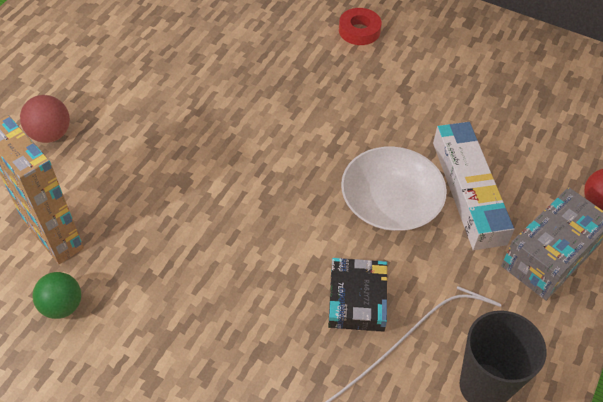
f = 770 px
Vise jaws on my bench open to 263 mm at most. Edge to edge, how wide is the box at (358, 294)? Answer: 69 mm
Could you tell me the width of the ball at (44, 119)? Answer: 65 mm
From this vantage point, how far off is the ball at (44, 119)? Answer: 1060 mm
